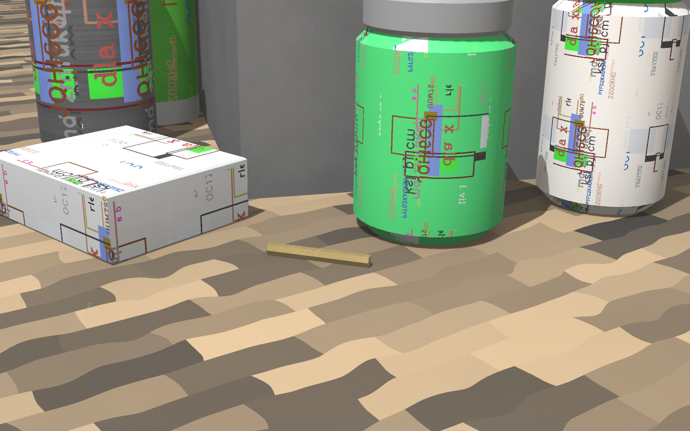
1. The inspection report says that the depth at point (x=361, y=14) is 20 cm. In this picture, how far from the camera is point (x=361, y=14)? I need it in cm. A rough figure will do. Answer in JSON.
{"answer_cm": 20}
